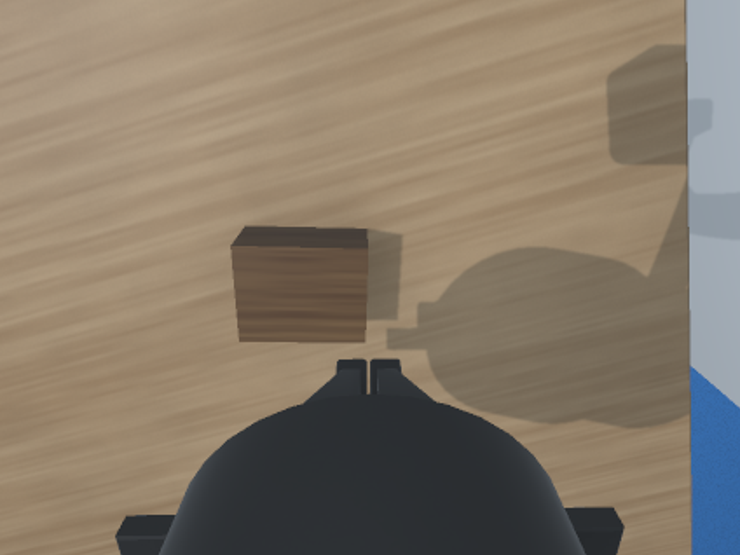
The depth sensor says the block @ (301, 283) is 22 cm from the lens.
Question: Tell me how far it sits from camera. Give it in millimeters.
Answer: 220 millimetres

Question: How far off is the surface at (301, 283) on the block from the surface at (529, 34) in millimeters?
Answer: 147 millimetres

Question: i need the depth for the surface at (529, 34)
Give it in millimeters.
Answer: 213 millimetres

